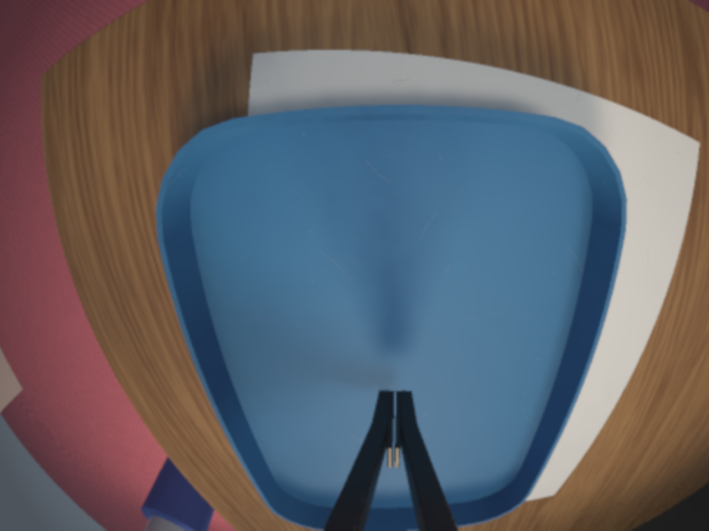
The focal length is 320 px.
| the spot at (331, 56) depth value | 11.3 cm. |
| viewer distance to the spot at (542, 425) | 16.6 cm. |
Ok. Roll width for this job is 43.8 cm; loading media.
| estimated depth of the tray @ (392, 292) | 14.4 cm. |
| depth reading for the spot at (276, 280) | 14.7 cm. |
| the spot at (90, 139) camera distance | 13.1 cm. |
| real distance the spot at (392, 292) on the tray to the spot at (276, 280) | 5.3 cm. |
